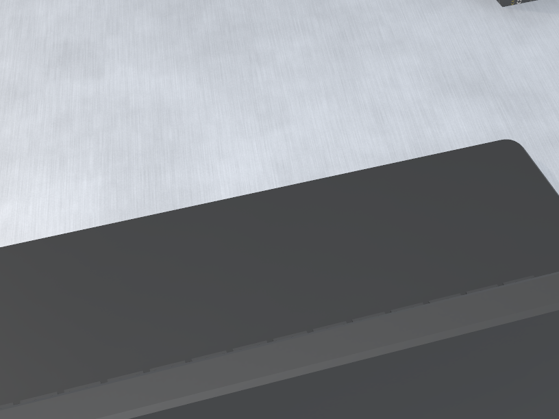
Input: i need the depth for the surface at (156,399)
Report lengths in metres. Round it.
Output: 0.16
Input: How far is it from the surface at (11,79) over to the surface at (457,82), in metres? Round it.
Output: 0.28
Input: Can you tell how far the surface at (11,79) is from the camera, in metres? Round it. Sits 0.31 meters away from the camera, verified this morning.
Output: 0.31
